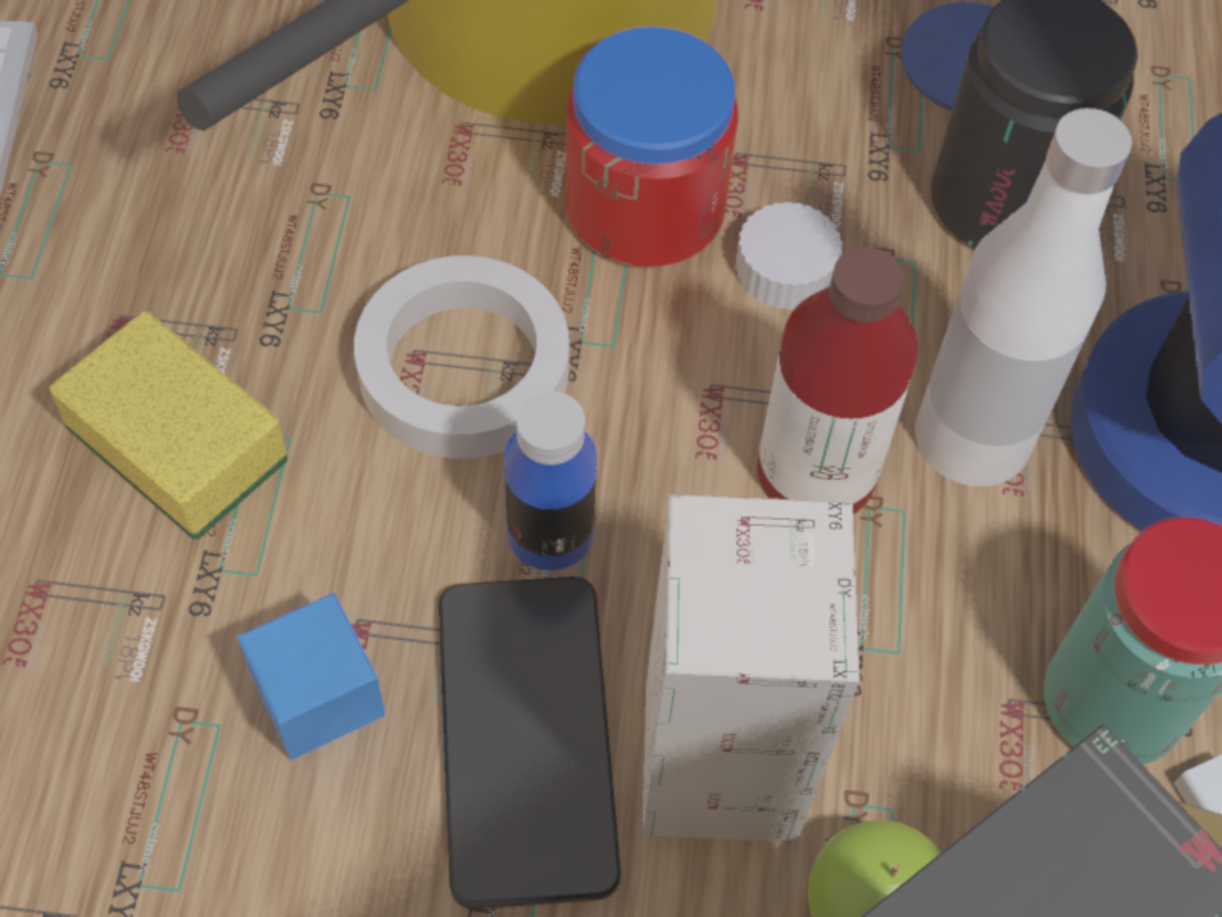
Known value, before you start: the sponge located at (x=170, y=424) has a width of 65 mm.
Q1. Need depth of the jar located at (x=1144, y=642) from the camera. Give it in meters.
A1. 0.683m

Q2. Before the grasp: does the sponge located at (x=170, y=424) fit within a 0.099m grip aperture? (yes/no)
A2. yes

